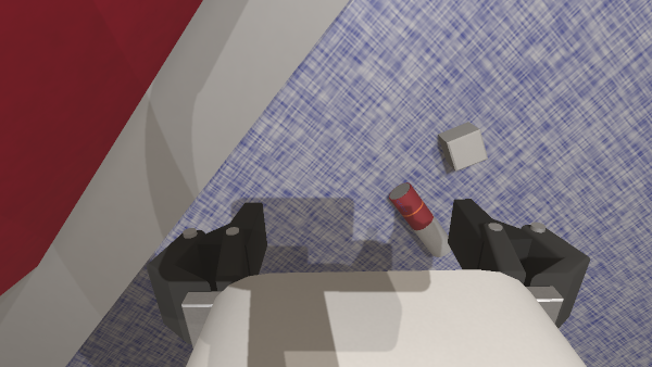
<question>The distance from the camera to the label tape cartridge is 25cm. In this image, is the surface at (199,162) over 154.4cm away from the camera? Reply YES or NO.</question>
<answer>NO</answer>
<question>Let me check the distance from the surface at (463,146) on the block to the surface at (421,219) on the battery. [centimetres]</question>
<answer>6.8</answer>
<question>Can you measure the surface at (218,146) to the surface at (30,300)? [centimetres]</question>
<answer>118.8</answer>
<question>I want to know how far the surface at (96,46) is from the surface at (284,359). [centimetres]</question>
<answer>87.8</answer>
